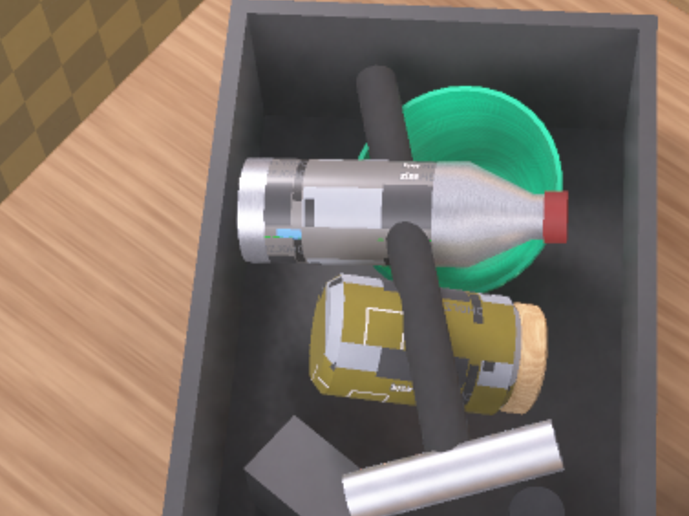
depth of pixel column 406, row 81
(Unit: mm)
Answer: About 1174 mm.
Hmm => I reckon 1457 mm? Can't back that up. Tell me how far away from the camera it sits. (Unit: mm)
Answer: About 1174 mm.
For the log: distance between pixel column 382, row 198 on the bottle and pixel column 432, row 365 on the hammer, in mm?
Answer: About 115 mm.
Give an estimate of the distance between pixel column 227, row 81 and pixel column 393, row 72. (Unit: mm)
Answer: About 122 mm.
